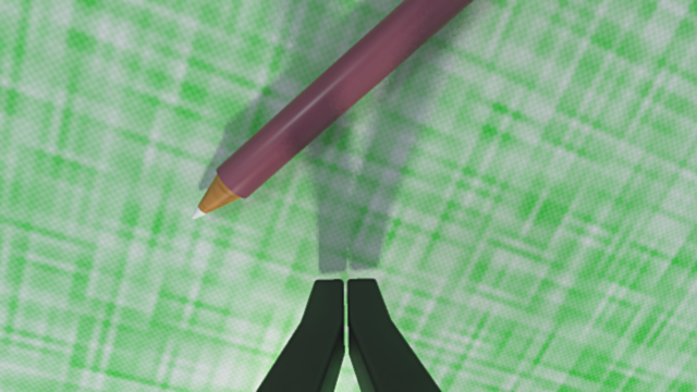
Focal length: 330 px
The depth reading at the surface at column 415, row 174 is 10.4 cm.
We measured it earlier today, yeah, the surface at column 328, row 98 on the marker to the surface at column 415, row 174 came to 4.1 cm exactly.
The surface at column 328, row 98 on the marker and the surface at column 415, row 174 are 4.1 cm apart.
